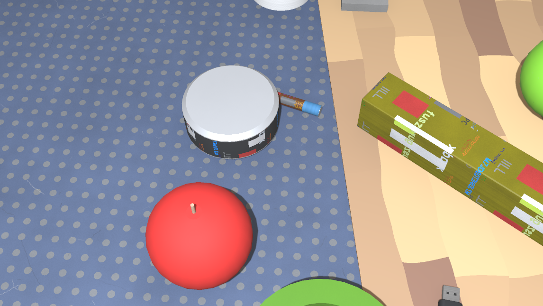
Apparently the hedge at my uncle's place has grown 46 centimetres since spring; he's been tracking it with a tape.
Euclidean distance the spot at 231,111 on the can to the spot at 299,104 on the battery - 7.1 centimetres
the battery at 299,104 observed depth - 54.2 centimetres
